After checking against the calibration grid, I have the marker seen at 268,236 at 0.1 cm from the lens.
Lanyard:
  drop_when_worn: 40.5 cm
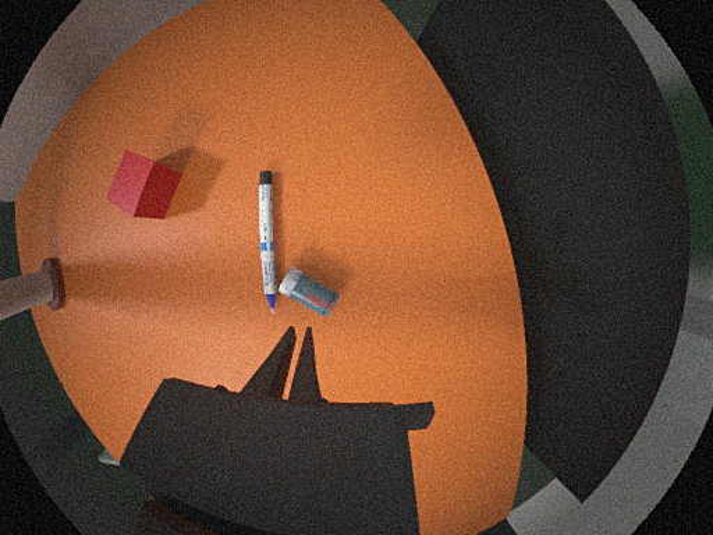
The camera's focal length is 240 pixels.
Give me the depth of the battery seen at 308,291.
20.1 cm

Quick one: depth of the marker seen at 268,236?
It looks closer to 20.3 cm, so I'd double-check that 0.1 cm.

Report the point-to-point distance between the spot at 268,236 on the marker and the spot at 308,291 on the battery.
6.2 cm

